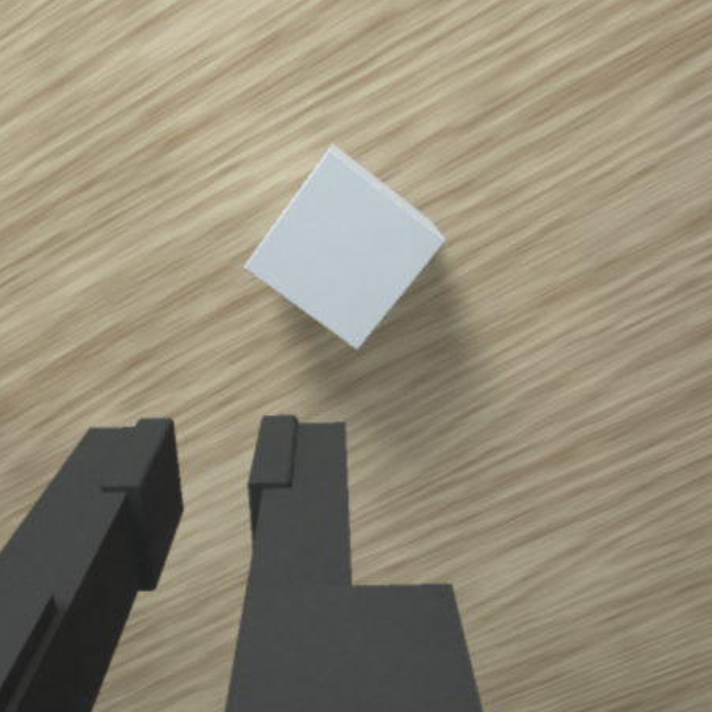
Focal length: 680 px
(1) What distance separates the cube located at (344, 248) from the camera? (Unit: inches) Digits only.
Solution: 8.7
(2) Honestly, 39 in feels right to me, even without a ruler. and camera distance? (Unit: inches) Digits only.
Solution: 8.7
